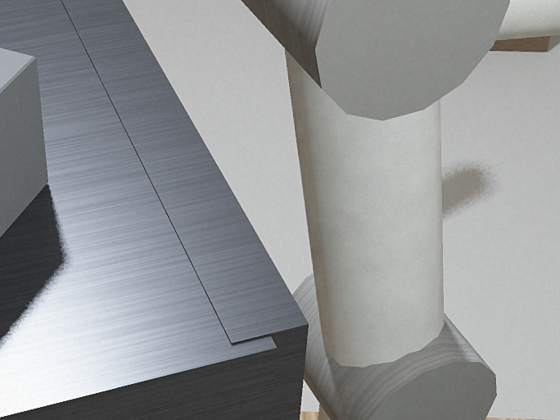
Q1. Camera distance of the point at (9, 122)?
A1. About 23.6 centimeters from the camera.

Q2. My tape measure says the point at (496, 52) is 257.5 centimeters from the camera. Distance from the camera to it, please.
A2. That's 257.5 centimeters.

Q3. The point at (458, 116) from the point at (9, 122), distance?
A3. I get 218 centimeters.

